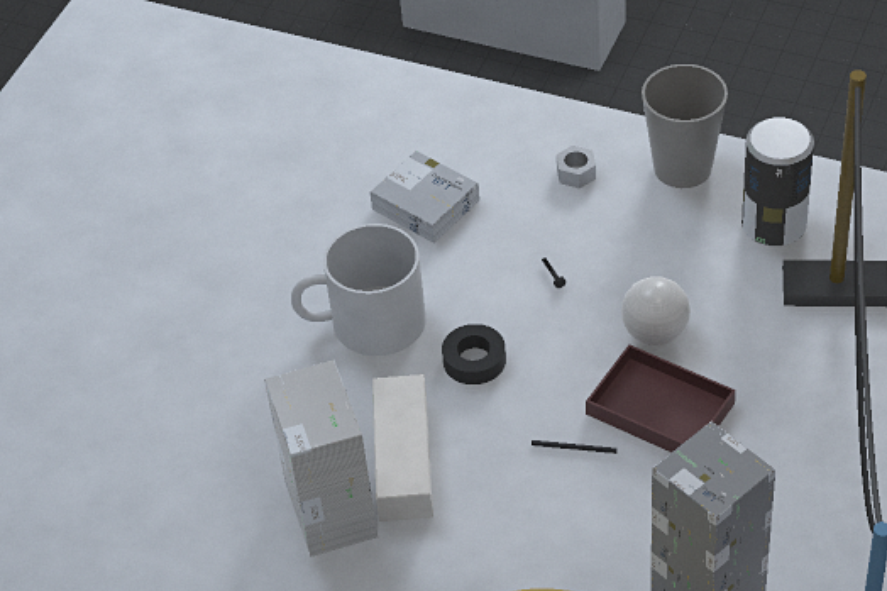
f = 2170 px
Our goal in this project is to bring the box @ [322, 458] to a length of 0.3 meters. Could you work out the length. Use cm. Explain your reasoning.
Depth ~ 193.2 cm
Endpoints: (301, 370), (345, 546)
Size in the image = sqrt((345 - 301)**2 + (546 - 370)**2) = 181 px
True size = depth * size in the image / focal length = 193.2 * 181 / 2170 = 16.1 cm
